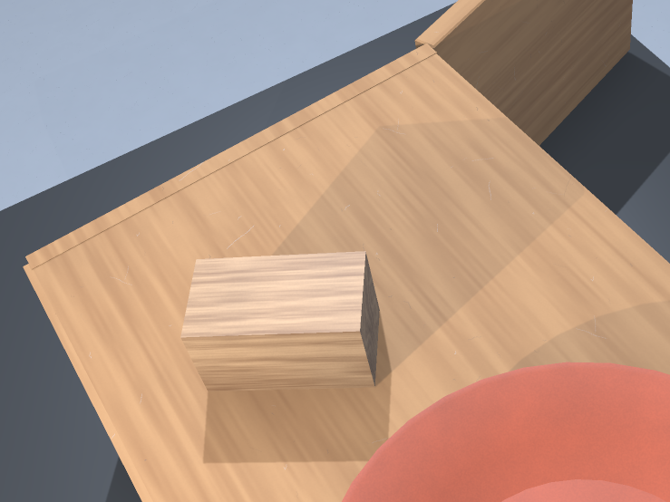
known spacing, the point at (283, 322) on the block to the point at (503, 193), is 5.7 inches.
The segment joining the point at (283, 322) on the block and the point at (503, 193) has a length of 5.7 inches.
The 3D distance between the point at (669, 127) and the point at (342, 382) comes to 16 inches.
